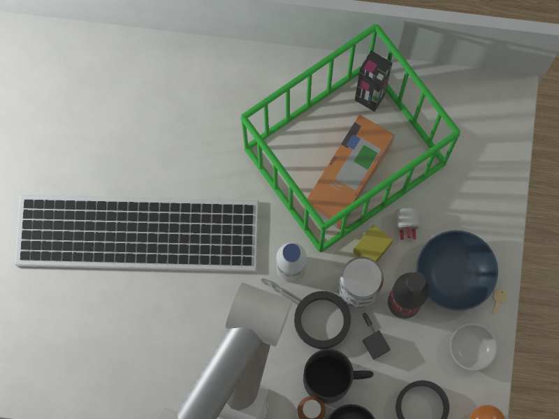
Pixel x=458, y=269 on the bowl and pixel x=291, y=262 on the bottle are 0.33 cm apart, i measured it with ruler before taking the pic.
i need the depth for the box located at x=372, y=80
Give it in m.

2.32 m

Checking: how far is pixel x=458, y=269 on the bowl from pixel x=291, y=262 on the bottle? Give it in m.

Roughly 0.33 m. The 0.33 cm figure must have the wrong number or unit.

